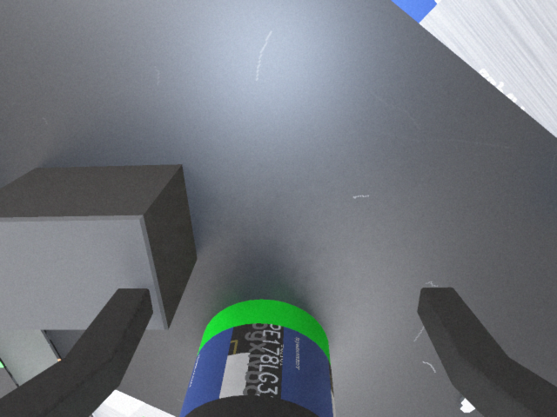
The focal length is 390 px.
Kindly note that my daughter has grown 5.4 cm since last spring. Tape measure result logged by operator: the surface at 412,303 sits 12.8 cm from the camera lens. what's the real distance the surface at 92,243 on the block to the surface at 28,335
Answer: 7.7 cm
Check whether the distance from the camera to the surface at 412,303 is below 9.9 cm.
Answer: no
